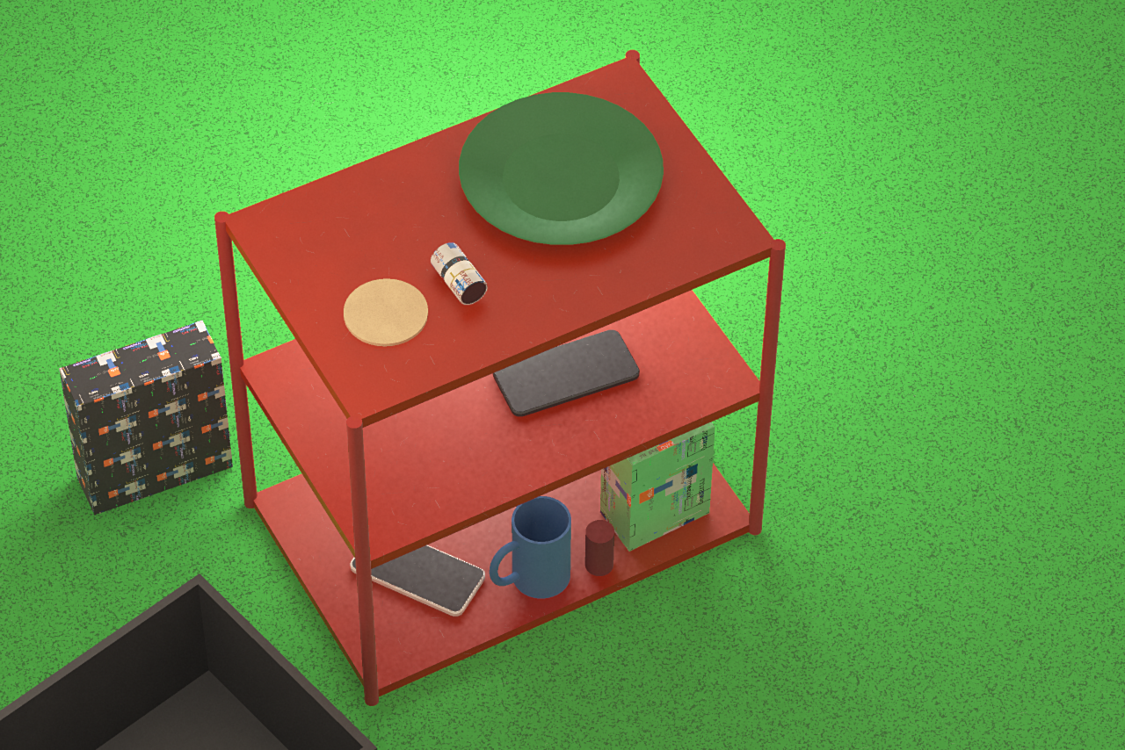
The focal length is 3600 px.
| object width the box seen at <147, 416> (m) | 0.18 |
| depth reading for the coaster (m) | 3.7 |
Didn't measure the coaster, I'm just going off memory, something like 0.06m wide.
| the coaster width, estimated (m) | 0.09 |
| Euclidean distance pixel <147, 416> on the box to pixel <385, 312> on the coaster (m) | 0.48 |
